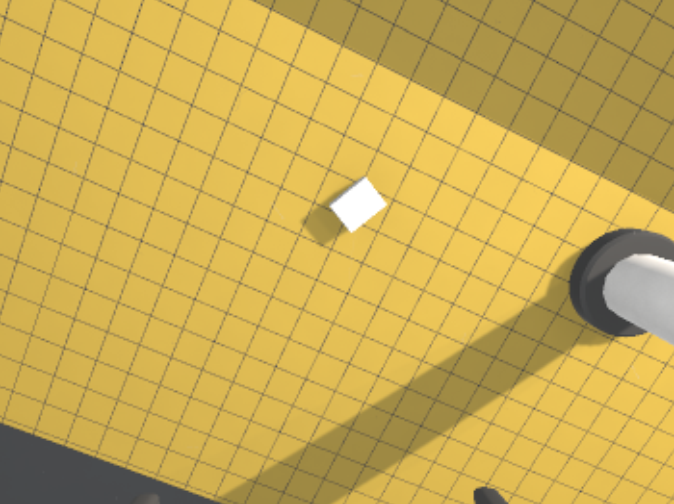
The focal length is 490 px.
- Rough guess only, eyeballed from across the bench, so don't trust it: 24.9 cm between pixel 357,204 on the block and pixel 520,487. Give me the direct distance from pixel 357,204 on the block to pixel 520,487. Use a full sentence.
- The vector from pixel 357,204 on the block to pixel 520,487 has a length of 31.7 cm.
